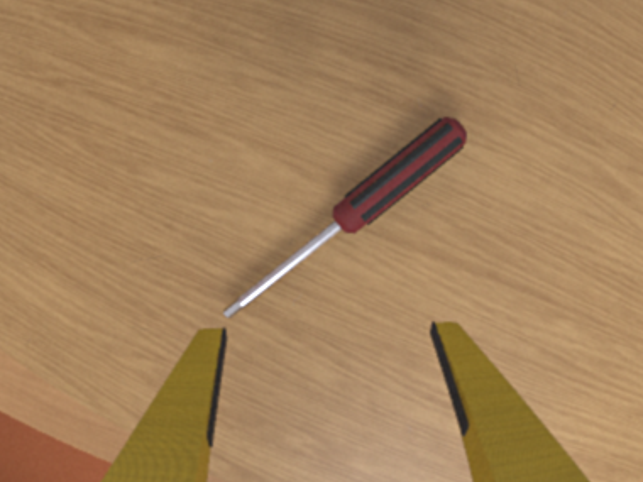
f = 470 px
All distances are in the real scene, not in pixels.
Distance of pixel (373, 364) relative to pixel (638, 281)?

The straight-line distance between pixel (638, 281) and pixel (373, 364) is 0.146 m.

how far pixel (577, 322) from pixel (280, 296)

Measured point to point, pixel (577, 322) and pixel (280, 296) are 0.151 m apart.

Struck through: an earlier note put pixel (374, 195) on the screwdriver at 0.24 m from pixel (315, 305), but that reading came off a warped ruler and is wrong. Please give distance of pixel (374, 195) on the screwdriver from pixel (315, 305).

The distance from pixel (374, 195) on the screwdriver to pixel (315, 305) is 0.061 m.

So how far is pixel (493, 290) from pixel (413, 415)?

Pixel (493, 290) and pixel (413, 415) are 0.074 m apart.

